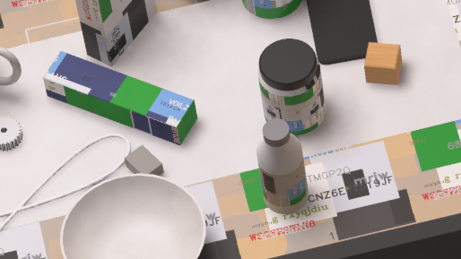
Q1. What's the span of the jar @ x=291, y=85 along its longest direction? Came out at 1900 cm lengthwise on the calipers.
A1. I think there's been a mix-up: it looks like 12 cm, not 1900 cm.

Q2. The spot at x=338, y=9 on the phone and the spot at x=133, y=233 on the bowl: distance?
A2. 38 cm.

